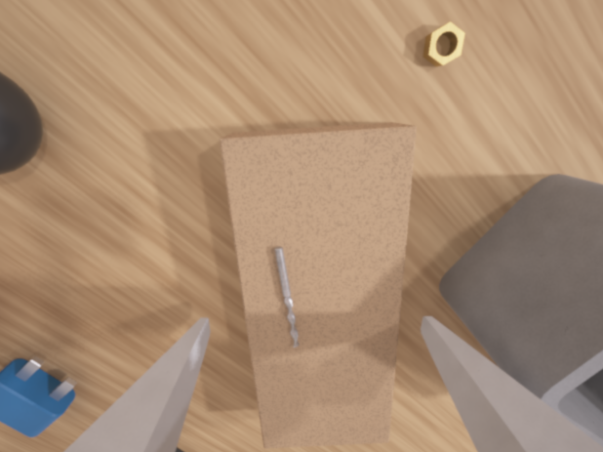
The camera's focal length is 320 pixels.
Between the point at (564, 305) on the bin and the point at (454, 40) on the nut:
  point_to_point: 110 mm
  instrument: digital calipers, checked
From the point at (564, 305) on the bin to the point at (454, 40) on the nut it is 110 mm.
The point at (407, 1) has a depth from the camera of 132 mm.
